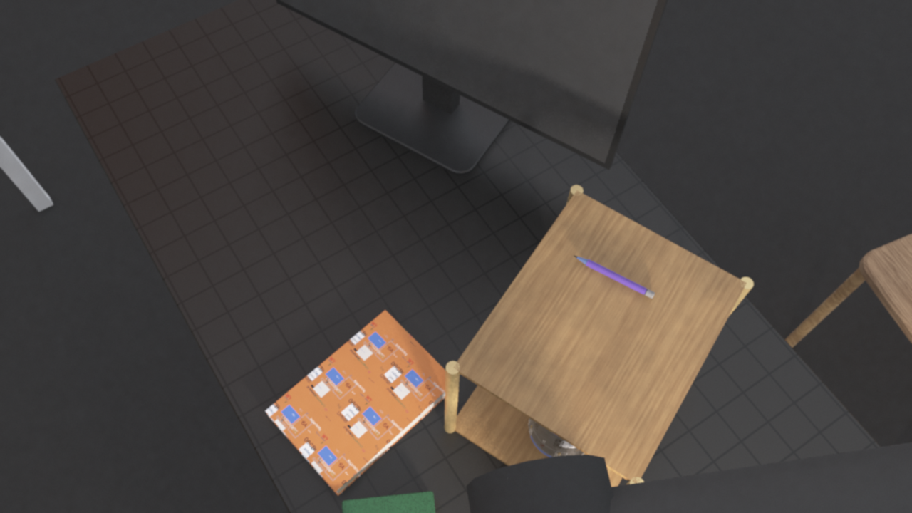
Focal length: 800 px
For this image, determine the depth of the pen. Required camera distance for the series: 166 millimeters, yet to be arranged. Its depth is about 901 millimeters.
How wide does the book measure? Roughly 146 millimeters.
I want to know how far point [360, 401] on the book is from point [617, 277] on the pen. 379 millimeters or so.
